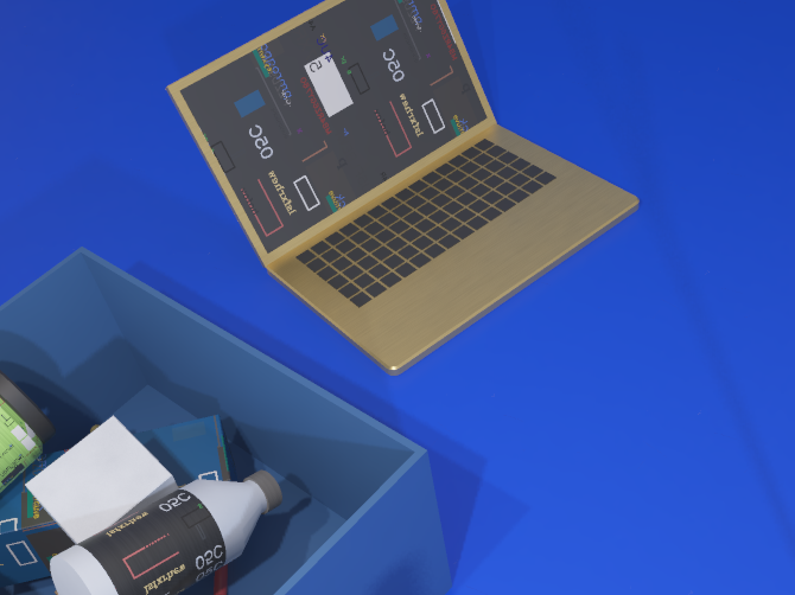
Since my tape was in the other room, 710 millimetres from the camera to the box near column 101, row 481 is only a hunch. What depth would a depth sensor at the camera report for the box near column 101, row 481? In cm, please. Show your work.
Physical size ≈ 7.9 cm
Edges: (56, 522), (147, 450)
Size in pixels = √((147 − 56)² + (522 − 450)²) = 116 px
Focal length ≈ 940 px
Depth = focal length × physical size / size in pixels = 940 × 7.9 / 116 = 64.0 cm
